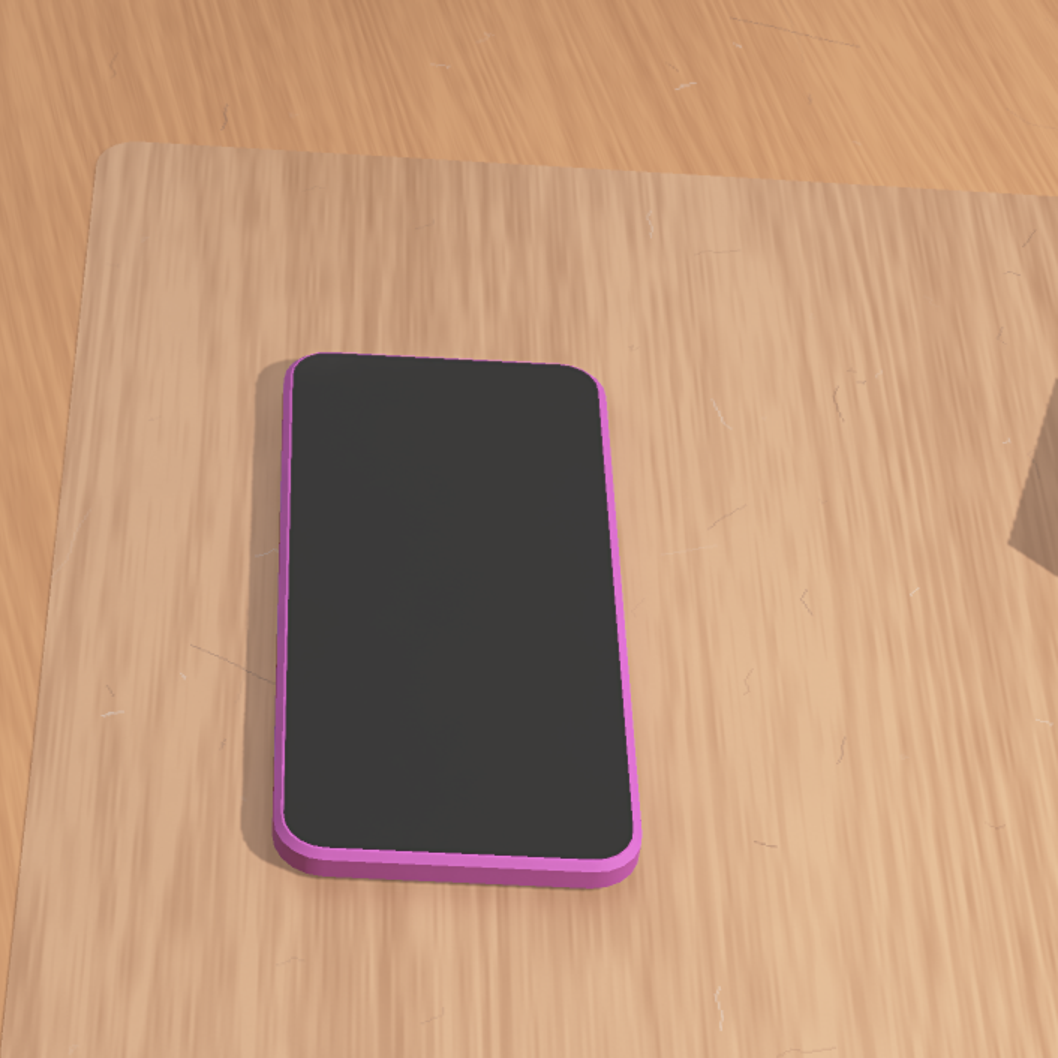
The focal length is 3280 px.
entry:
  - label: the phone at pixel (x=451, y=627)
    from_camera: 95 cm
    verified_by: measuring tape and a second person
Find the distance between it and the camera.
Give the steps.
Distance = 95.0 cm (from the question)
So the depth is 95.0 cm.
